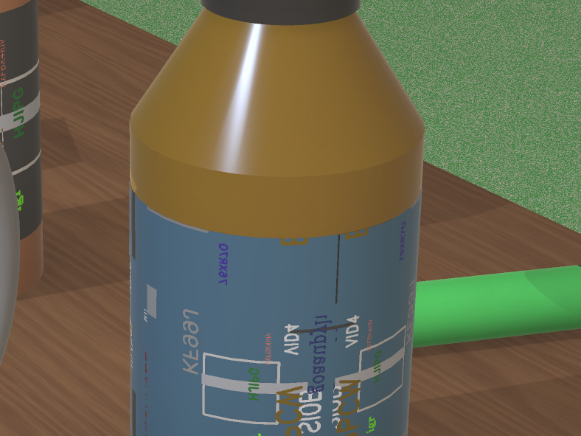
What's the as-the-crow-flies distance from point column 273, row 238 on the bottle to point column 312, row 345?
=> 2.3 cm
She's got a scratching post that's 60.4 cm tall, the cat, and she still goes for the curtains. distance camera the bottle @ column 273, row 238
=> 34.3 cm
